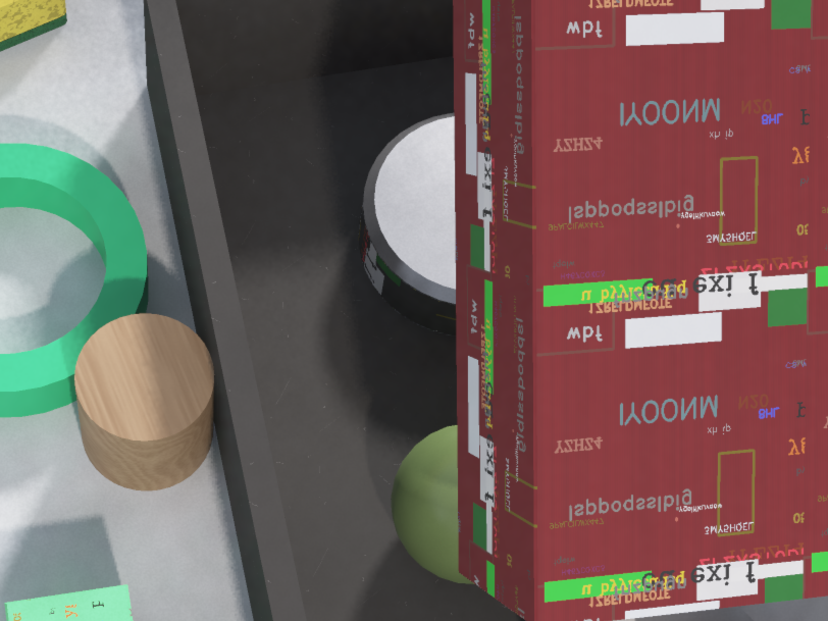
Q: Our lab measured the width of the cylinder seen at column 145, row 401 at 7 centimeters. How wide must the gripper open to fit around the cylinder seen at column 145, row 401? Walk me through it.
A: Actual span = 7.0 cm, as given
No estimate is needed, so the answer is 7.0 cm.
